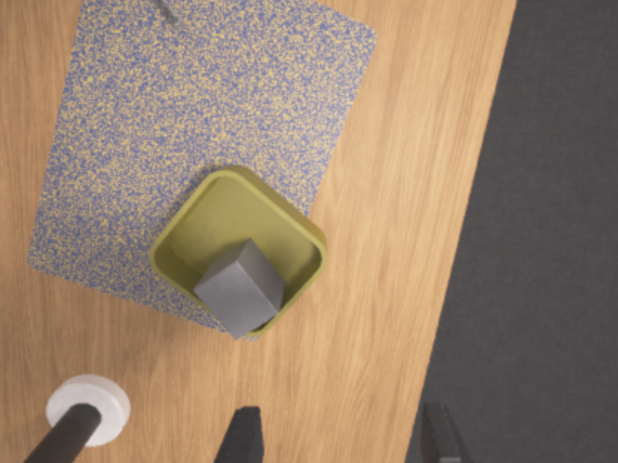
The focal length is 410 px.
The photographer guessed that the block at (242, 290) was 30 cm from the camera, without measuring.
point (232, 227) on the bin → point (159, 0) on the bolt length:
22 cm
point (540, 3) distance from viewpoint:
112 cm
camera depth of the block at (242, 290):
39 cm
